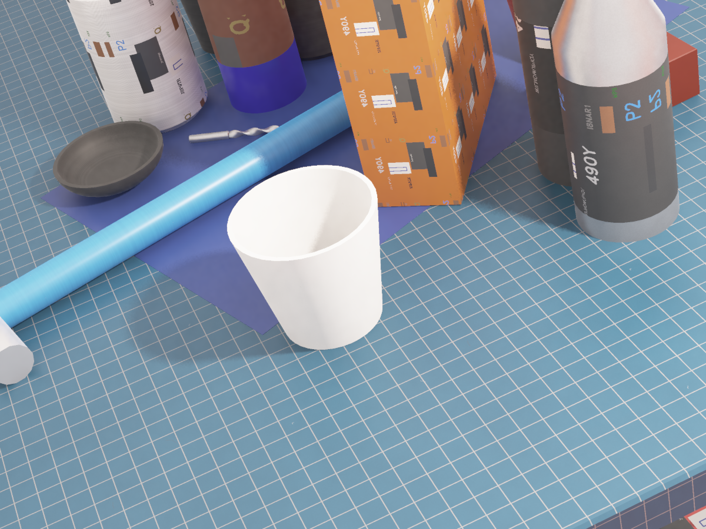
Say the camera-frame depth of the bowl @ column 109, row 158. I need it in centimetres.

95.5 centimeters.

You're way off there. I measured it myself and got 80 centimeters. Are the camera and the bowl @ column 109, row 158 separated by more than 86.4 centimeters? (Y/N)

N.

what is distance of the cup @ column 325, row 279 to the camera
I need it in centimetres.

59.1 centimeters.

